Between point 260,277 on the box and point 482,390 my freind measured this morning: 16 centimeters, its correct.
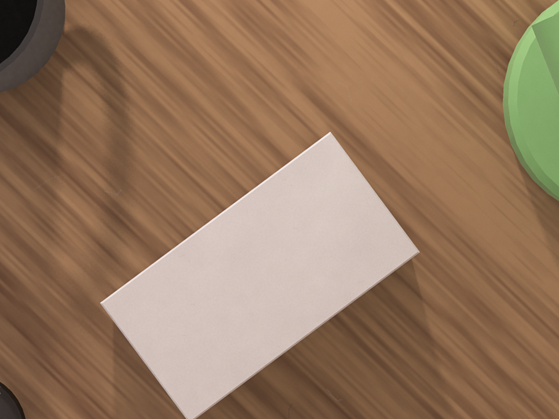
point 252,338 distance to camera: 113 centimeters
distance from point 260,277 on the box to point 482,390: 16 centimeters
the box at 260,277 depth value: 113 centimeters
